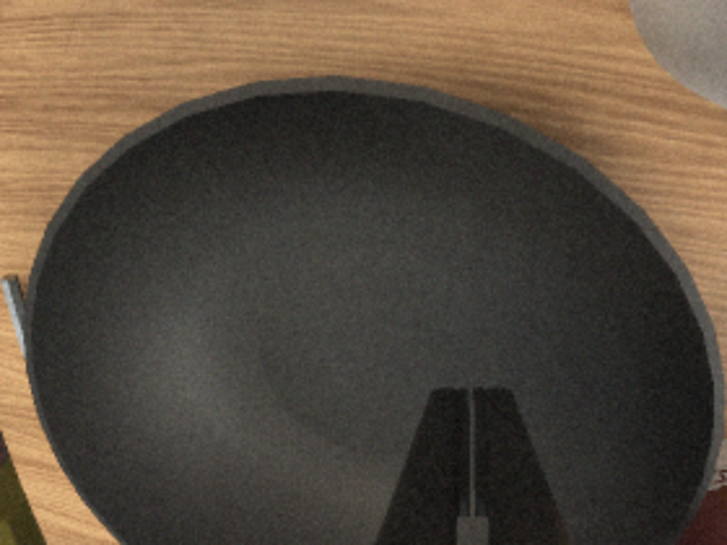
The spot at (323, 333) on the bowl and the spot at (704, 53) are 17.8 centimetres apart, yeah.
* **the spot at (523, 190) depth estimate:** 19.1 centimetres
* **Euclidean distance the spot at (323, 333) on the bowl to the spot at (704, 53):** 17.8 centimetres
